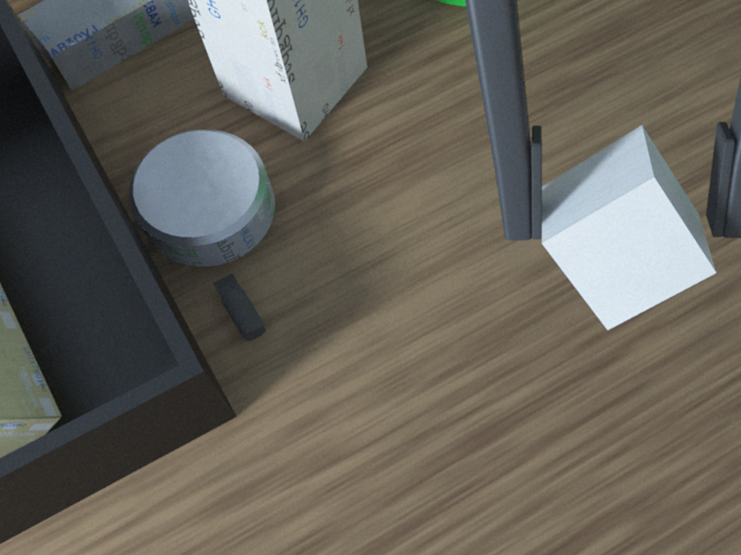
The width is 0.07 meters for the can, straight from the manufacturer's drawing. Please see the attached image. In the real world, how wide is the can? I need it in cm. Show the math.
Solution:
Actual size ≈ 7.0 cm (your figure)
Answer: 7.0 cm
